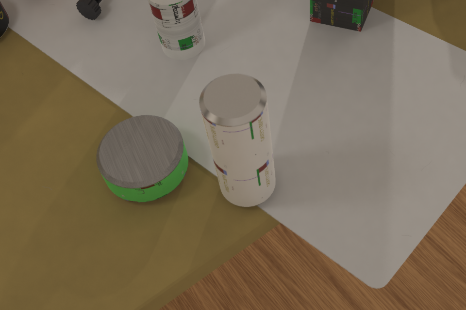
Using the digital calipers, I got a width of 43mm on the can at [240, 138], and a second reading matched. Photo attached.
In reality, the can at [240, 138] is 43mm wide.
